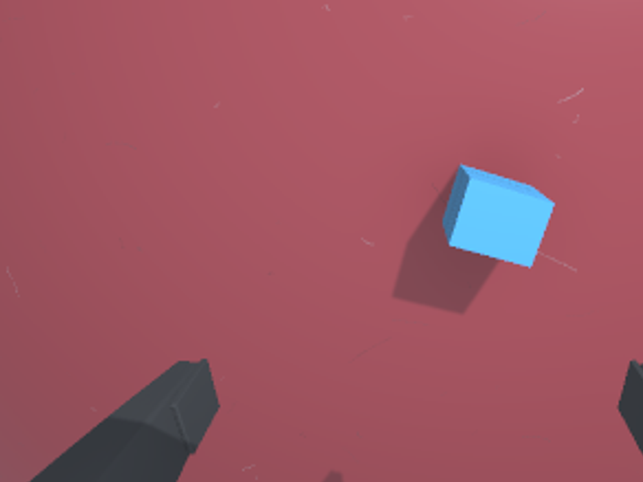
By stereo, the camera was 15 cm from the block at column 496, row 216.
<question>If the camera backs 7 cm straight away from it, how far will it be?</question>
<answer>22 cm</answer>
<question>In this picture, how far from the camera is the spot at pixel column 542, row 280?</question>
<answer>18.5 cm</answer>
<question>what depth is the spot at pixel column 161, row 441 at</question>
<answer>7 cm</answer>
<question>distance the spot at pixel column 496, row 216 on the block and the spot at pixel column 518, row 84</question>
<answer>5.7 cm</answer>
